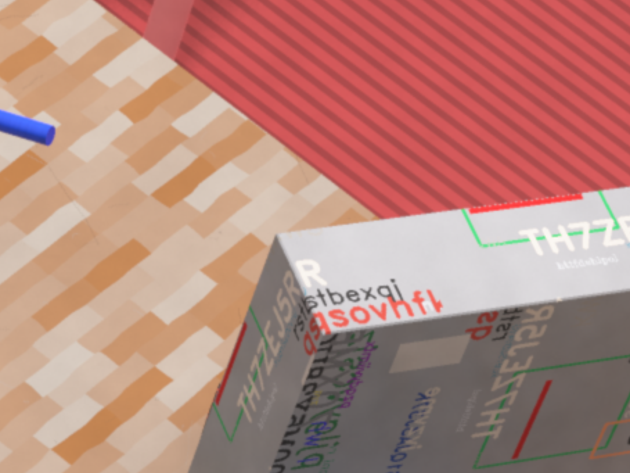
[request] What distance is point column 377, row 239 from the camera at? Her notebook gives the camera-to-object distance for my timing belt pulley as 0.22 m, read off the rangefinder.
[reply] 2.01 m
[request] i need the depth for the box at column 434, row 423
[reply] 2.05 m
